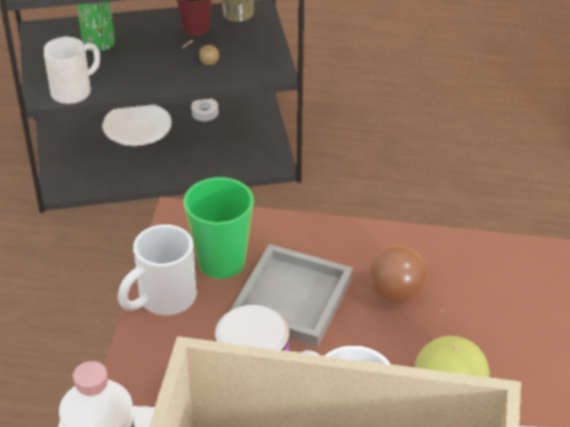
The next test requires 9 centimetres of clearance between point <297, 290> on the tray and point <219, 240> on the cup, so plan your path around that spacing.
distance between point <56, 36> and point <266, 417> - 163.1 centimetres.
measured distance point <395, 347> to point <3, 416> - 105.2 centimetres.
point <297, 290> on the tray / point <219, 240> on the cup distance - 11.3 centimetres.
